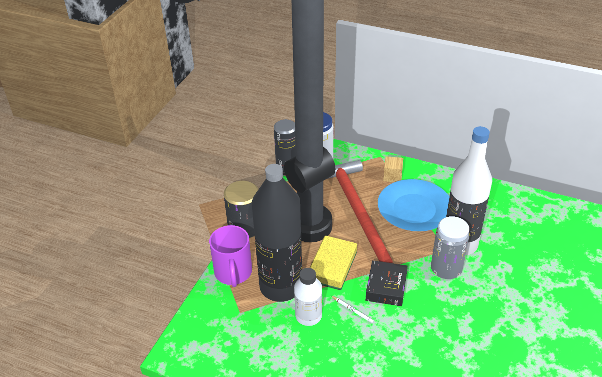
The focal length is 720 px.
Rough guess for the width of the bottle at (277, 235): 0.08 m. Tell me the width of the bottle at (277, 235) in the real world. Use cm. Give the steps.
Distance ~ 132.2 cm
Opposite edges: (254, 234), (300, 231)
Span in pixels = sqrt((300 - 254)**2 + (234 - 231)**2) = 46 px
Physical span = distance * span in pixels / focal length = 132.2 * 46 / 720 = 8.4 cm
